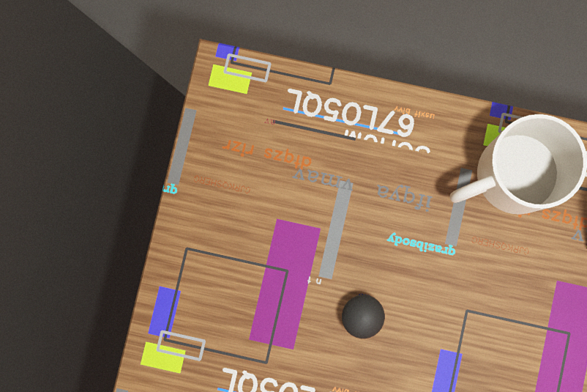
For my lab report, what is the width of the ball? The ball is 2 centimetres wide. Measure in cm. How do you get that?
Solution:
Physical size = 2.0 cm (given)
No estimate is needed, so the answer is 2.0 cm.
